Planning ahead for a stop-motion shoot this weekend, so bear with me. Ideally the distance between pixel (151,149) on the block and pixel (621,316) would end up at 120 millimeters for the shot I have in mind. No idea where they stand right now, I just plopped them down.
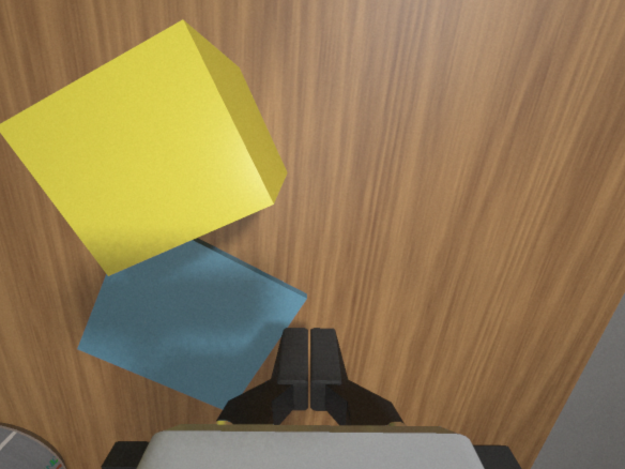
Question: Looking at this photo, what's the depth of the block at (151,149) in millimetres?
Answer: 63 millimeters

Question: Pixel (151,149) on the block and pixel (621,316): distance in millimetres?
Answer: 1840 millimeters

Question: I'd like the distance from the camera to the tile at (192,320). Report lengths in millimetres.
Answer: 133 millimeters

